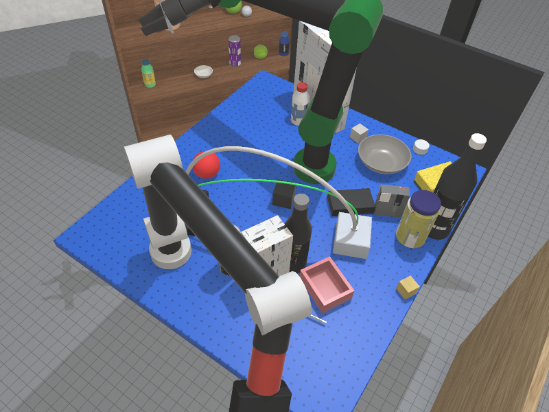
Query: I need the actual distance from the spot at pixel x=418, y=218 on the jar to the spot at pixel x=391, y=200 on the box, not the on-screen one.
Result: 5 in.
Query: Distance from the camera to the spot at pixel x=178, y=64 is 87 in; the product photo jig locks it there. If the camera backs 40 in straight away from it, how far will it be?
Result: 127 in.
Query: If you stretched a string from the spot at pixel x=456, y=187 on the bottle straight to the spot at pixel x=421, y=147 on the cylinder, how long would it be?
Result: 14 in.
